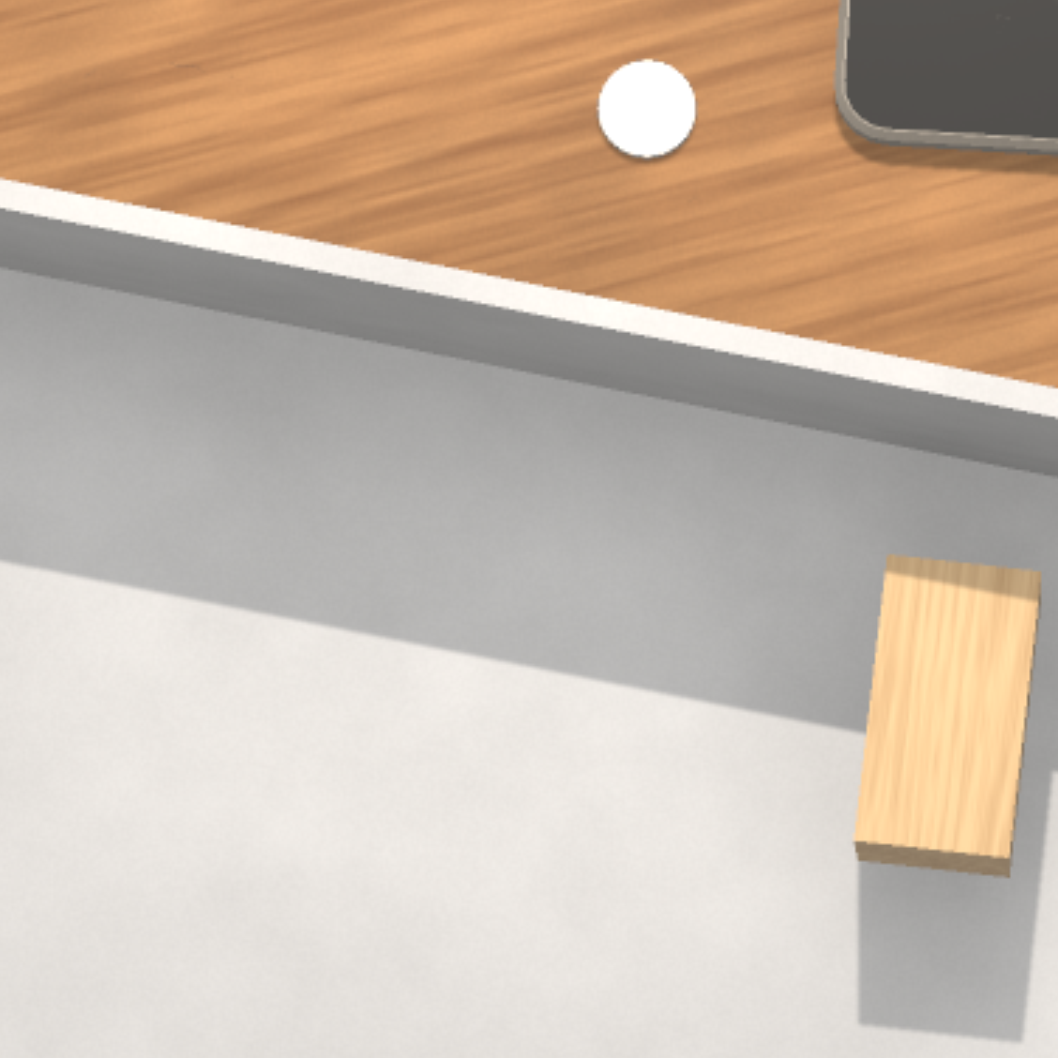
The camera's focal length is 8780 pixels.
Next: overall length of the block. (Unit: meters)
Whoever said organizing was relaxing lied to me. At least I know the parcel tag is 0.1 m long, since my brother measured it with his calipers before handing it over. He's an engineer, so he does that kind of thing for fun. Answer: About 0.05 m.
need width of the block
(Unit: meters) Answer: About 0.03 m.
